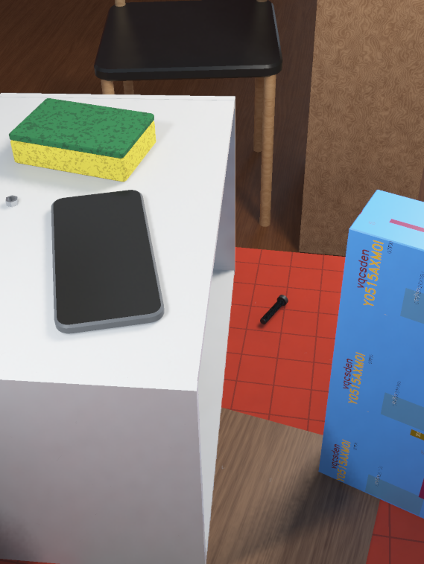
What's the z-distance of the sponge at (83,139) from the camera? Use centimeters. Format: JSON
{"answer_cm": 64.9}
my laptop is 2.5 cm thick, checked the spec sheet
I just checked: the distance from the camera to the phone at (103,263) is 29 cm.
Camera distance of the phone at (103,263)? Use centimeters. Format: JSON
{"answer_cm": 29}
